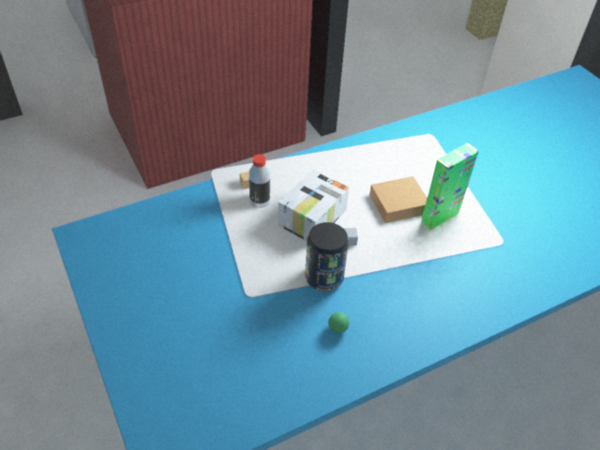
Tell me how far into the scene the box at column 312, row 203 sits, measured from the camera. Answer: 140.8 cm
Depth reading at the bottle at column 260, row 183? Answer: 144.3 cm
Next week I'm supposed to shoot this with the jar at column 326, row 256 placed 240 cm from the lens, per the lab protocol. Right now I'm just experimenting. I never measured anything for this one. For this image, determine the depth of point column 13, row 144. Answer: 271 cm
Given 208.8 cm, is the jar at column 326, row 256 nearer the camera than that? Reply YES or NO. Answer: YES
